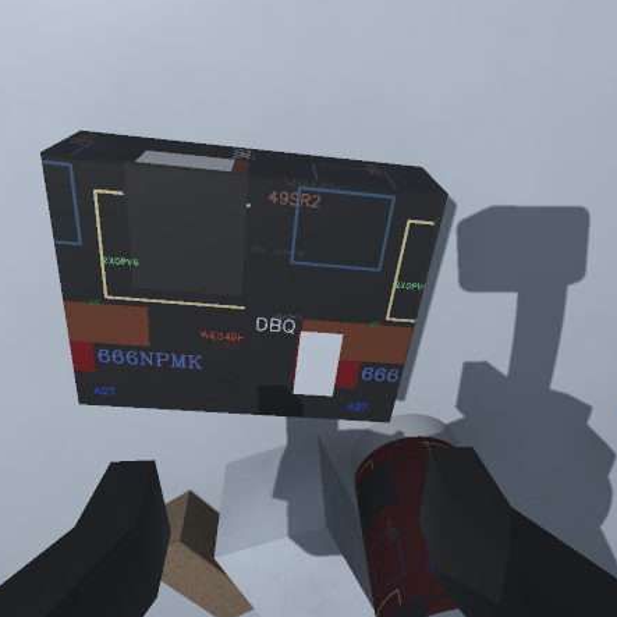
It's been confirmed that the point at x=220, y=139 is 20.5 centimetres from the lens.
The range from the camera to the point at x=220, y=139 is 20.5 centimetres.
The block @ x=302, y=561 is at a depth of 23.9 centimetres.
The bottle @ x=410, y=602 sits 19 centimetres from the camera.
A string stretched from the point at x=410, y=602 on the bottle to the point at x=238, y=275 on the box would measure 14 centimetres.
